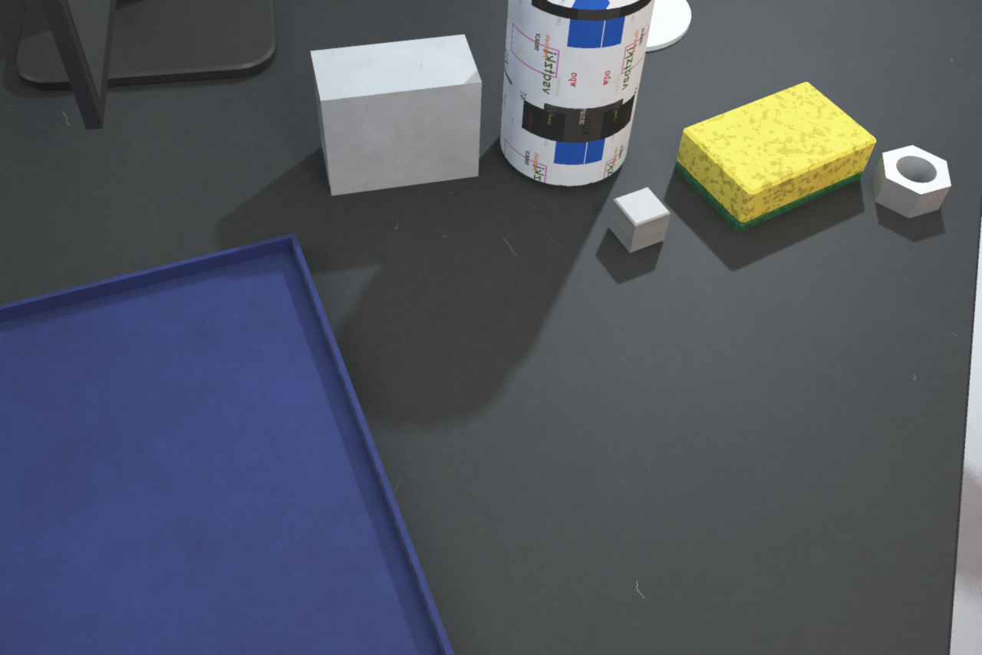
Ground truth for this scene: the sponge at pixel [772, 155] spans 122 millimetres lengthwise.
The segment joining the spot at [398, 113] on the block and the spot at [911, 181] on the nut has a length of 357 millimetres.
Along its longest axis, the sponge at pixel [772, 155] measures 122 millimetres.
